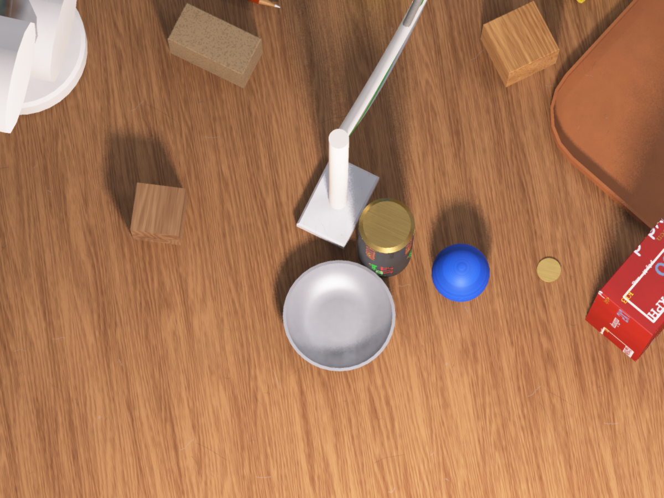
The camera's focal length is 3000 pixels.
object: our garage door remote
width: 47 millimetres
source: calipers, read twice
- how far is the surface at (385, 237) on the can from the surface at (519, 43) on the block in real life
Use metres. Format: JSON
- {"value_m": 0.26}
